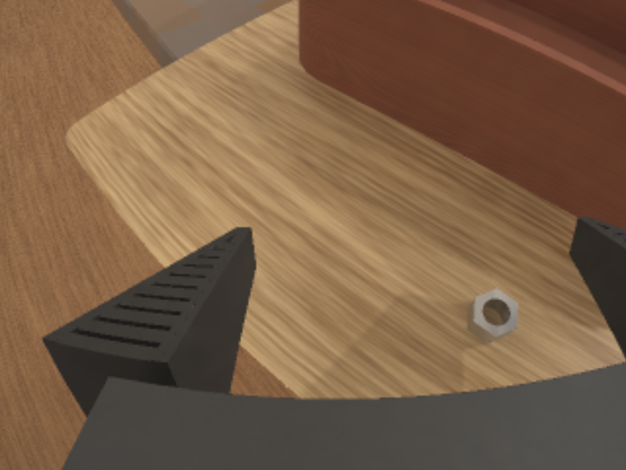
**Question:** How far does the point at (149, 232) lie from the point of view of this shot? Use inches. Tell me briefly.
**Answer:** The depth is 6.5 in.

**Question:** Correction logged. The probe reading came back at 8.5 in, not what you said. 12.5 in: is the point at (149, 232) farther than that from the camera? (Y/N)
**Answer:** N

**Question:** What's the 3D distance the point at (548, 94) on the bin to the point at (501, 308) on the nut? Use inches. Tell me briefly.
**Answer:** Straight line: 4.2 in.

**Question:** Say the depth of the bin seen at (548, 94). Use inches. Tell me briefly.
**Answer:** Depth: 6.9 in.

